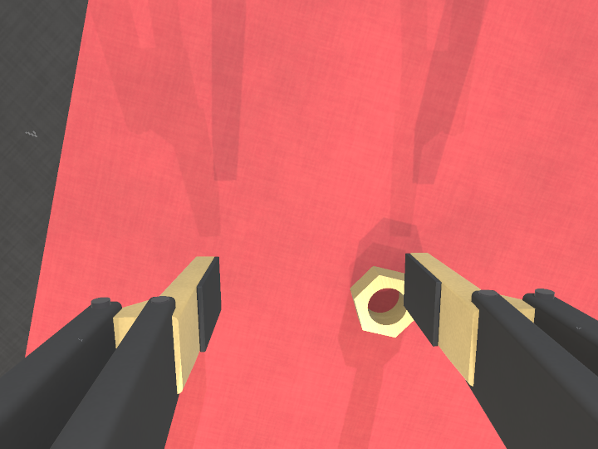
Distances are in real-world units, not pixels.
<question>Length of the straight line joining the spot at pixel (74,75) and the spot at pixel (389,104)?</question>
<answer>0.132 metres</answer>
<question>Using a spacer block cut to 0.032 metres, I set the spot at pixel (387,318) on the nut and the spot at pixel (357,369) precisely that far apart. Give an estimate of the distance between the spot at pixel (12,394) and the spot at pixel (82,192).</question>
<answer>0.131 metres</answer>
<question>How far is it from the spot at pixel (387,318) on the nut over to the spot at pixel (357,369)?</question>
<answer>0.032 metres</answer>
